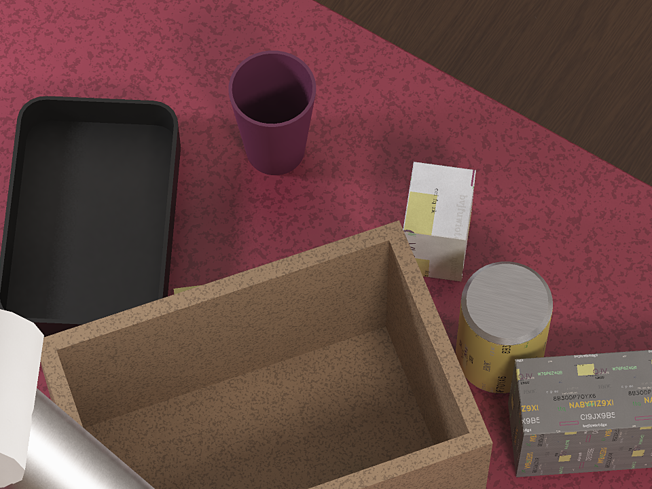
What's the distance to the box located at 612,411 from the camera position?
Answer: Roughly 1.93m.
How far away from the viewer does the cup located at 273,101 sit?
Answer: Roughly 2.12m.
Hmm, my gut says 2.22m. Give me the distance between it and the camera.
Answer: Roughly 2.12m.
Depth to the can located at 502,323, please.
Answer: Roughly 1.95m.
